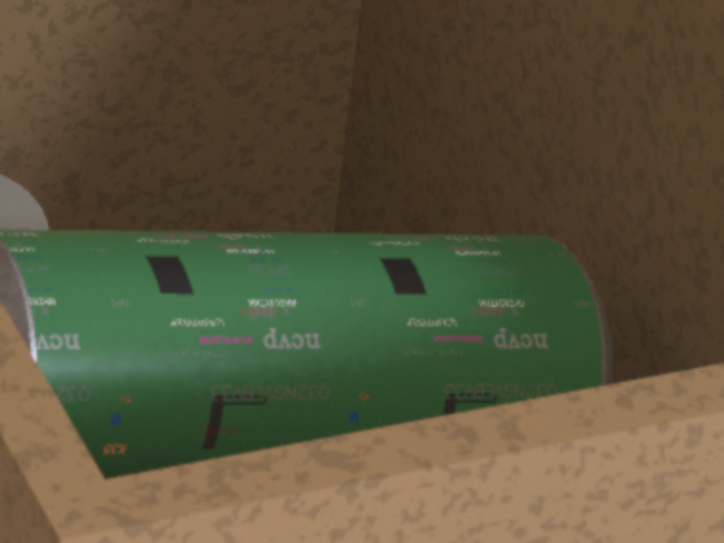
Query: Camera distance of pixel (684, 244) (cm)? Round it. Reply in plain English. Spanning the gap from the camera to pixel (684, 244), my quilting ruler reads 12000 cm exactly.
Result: That 12000 cm doesn't fit this picture. I'd estimate 99 cm.
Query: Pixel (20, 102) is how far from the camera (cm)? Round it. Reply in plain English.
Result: Maybe 111 cm.
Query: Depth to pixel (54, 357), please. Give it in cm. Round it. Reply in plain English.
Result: 93 cm or so.
